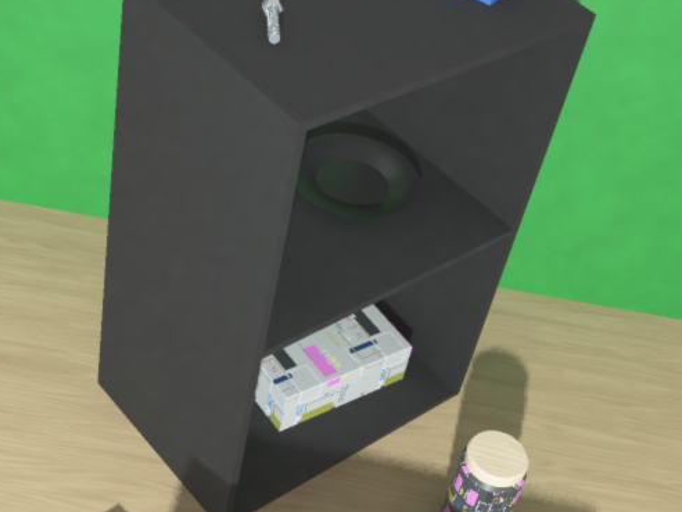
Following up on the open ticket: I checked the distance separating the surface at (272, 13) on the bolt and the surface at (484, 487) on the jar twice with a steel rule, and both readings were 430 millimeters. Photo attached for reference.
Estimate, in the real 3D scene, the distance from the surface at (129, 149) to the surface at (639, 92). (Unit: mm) Approx. 490 millimeters
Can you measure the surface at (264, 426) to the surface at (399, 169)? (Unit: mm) Approx. 261 millimeters
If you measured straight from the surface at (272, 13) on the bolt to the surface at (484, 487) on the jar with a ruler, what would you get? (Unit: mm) 430 millimeters
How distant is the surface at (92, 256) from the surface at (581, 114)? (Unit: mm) Approx. 500 millimeters
